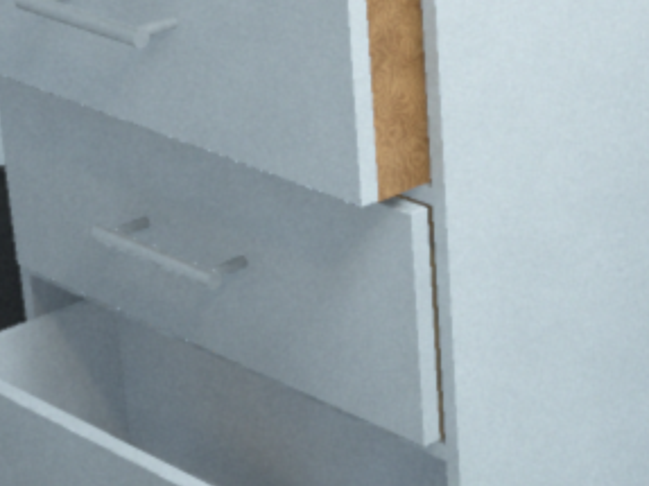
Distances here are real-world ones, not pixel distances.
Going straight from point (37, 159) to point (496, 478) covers 0.4 m.
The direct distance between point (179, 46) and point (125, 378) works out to 0.4 m.
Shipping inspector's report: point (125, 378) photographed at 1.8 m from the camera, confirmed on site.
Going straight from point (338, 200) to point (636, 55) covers 0.2 m.
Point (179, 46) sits 1.4 m from the camera.
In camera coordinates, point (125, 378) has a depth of 1.8 m.
